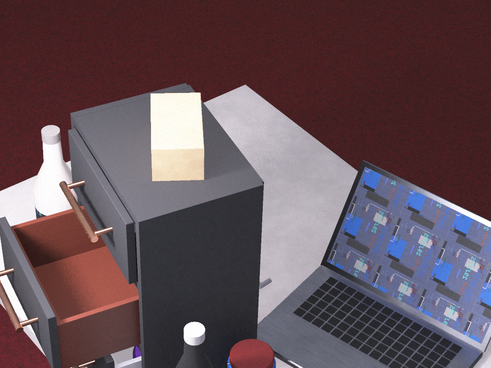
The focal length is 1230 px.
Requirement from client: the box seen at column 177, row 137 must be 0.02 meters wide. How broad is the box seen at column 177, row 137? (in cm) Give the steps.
Distance ≈ 170.7 cm
Opposite edges: (151, 137), (203, 136)
Apparent span = √((203 − 151)² + (137 − 136)²) = 52 px
Physical span = distance × apparent span / focal length = 170.7 × 52 / 1230 = 7.2 cm
